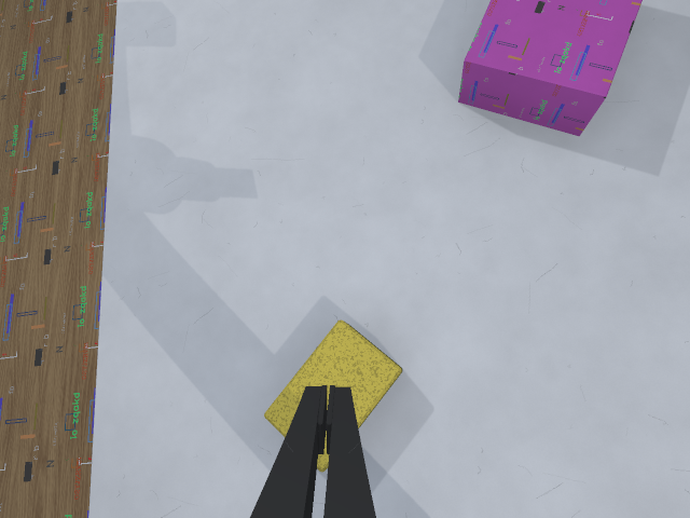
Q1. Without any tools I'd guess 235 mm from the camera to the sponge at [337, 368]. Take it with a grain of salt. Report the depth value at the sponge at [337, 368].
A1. Around 317 mm.

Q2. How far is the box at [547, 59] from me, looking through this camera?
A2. The camera is 323 mm from the box at [547, 59].

